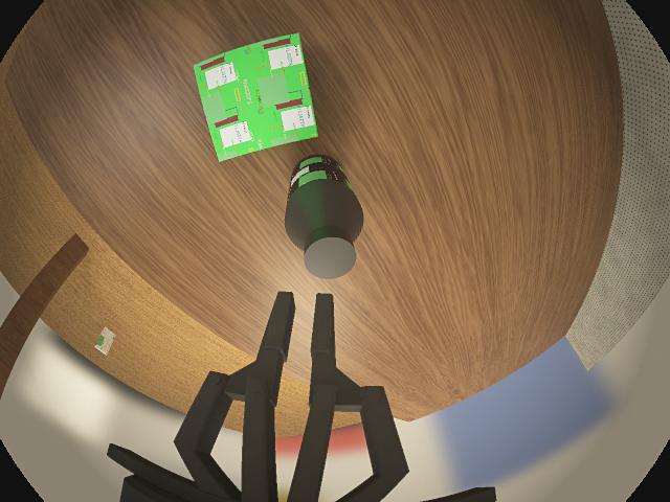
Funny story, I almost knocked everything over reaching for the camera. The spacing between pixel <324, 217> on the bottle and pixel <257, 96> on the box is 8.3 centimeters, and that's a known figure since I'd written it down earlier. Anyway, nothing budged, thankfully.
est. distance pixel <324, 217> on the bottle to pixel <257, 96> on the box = 8.3 centimeters
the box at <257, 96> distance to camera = 11.2 centimeters
